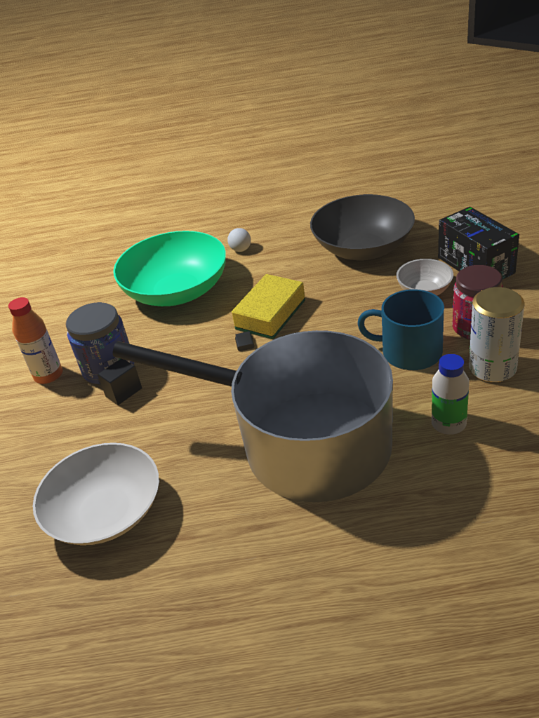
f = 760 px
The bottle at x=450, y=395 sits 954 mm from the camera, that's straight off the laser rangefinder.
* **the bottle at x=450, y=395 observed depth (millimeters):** 954
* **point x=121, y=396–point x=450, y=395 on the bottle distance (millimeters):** 474
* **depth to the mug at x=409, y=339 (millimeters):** 1065
